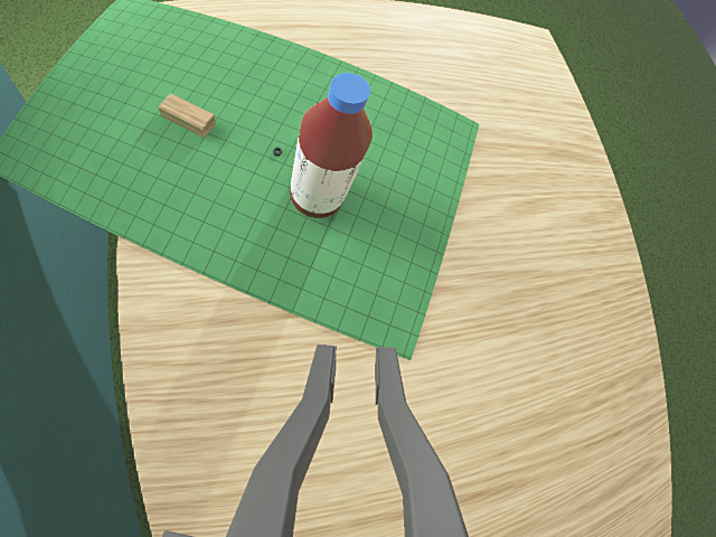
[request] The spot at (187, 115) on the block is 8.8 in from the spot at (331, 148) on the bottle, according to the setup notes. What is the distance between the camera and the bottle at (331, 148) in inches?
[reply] 12.6 in
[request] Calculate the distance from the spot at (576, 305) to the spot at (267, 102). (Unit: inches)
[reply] 19.4 in
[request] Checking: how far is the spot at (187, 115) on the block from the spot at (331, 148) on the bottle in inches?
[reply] 8.8 in
